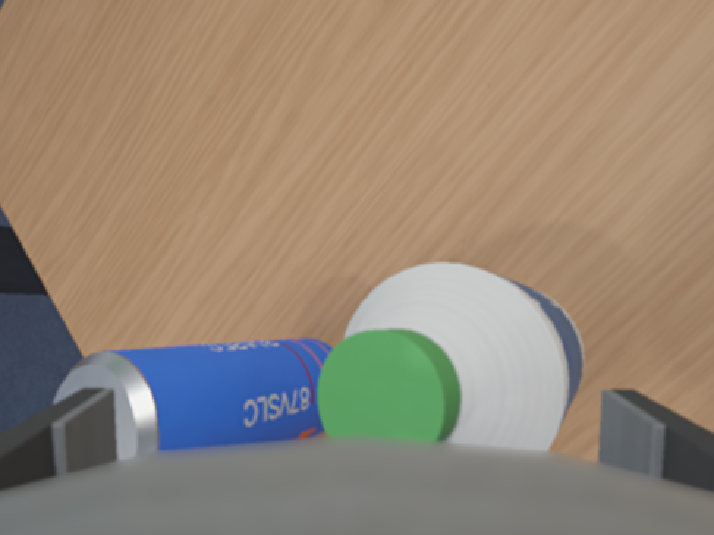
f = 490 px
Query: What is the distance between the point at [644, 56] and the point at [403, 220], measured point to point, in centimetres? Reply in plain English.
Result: About 12.9 cm, straight-line.
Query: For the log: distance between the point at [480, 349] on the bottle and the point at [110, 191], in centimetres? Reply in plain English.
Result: About 34.5 cm.
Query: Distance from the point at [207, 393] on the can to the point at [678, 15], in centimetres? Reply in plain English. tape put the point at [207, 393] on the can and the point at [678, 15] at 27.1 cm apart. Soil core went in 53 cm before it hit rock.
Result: The answer is 27.1 cm.
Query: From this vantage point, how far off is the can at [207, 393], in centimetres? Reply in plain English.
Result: Depth: 19.1 cm.
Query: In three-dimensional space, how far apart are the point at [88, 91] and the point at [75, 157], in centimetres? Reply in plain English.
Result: 6 cm
